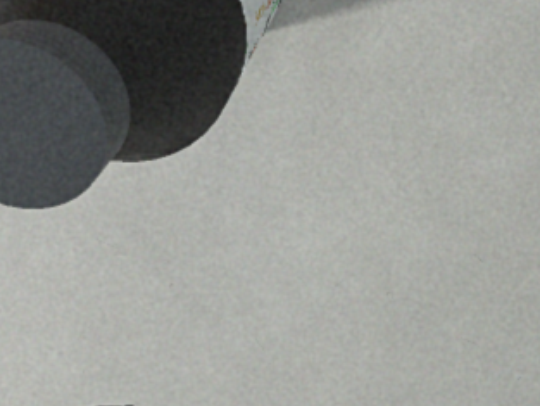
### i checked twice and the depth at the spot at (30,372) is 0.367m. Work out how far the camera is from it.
0.367m.

